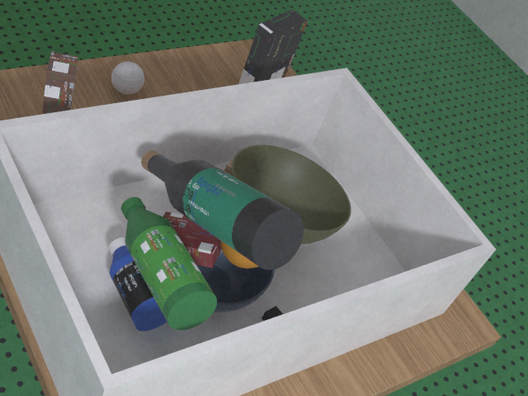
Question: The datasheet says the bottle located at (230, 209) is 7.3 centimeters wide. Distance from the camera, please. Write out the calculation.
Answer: Actual span = 7.3 cm (as stated)
Opposite edges: (203, 228), (236, 178)
Span in the image = √((236 - 203)² + (228 - 178)²) = 60 px
Focal length ≈ 770 px
Distance = focal length × actual span / span in the image = 770 × 7.3 / 60 = 93.7 cm
